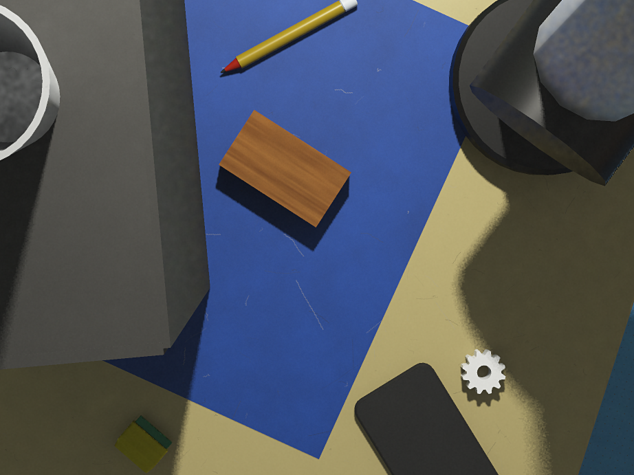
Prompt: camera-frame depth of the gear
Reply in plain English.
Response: I'd say 1.21 meters.

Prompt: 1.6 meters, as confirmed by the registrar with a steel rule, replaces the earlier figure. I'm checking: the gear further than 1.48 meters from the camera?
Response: yes

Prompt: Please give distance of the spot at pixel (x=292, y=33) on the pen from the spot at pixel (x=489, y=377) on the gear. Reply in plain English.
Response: Straight line: 0.39 meters.

